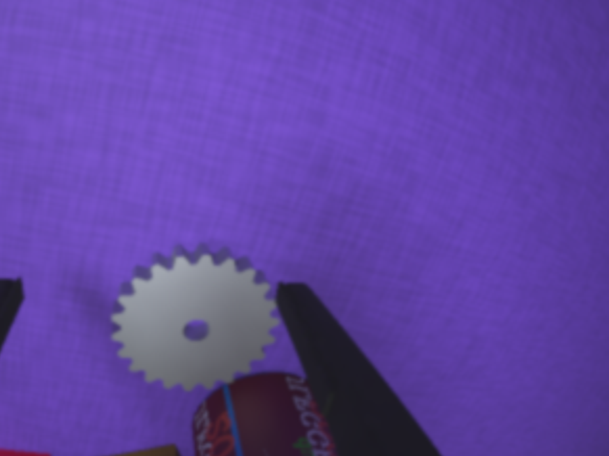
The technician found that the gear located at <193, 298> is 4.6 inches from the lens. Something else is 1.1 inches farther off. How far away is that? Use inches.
5.7 inches
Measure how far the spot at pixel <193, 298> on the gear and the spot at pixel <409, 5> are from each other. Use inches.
4 inches
